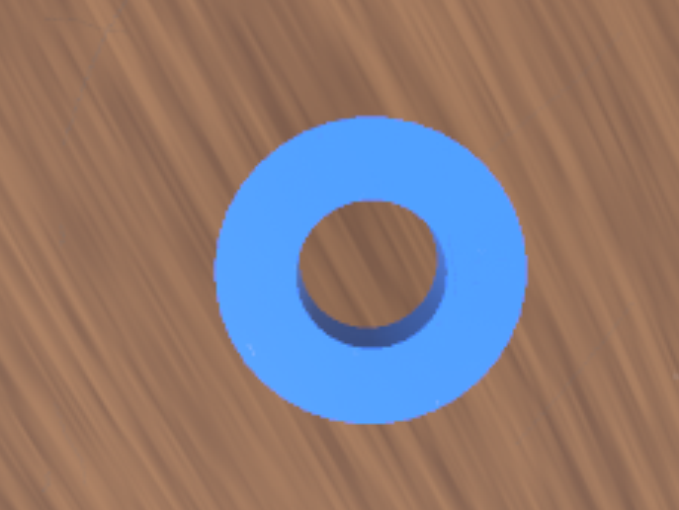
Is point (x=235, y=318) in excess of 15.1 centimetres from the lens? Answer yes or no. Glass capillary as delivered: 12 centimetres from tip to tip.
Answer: Yes
